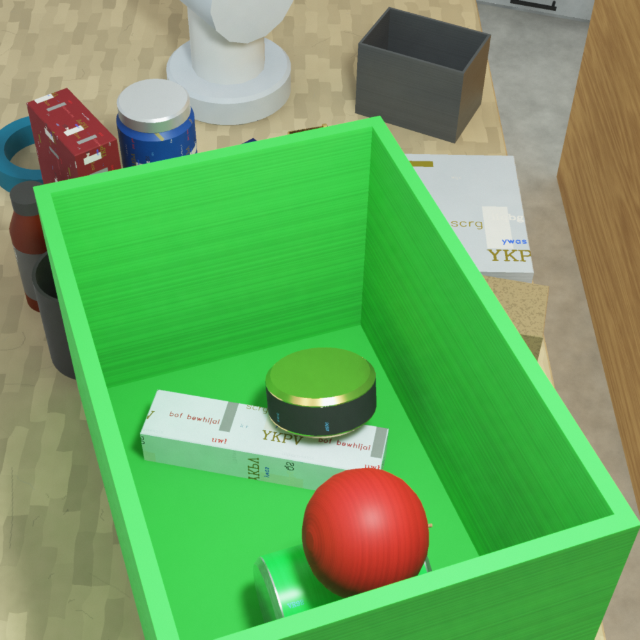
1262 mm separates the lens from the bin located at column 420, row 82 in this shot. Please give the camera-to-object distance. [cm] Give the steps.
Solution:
Depth = 126.2 cm (from the question)
There's nothing to calculate: the depth is 126.2 cm.
